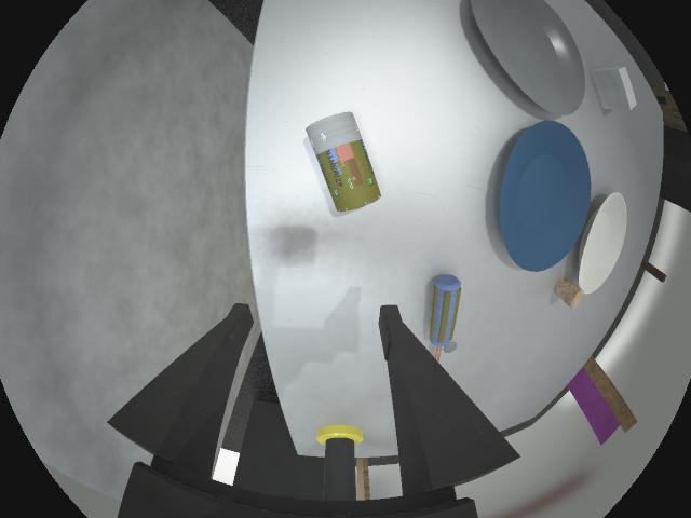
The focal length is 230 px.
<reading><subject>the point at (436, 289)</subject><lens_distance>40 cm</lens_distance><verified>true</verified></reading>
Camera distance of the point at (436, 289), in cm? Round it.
40 cm
